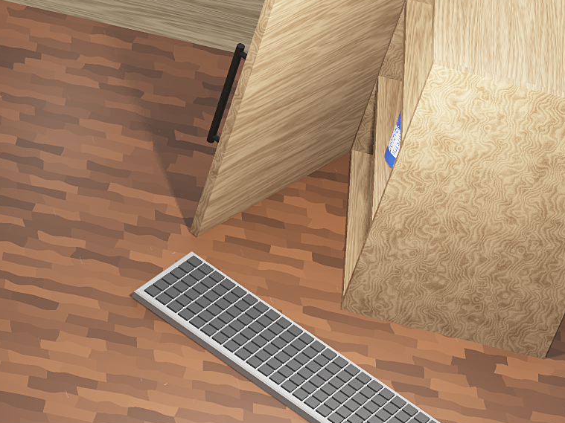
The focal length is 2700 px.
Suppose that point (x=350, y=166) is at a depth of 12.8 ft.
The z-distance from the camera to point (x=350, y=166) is 12.8 ft.
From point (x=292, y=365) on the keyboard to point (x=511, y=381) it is 1 ft.
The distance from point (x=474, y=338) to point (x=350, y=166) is 1.2 ft.
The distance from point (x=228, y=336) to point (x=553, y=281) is 1.5 ft.
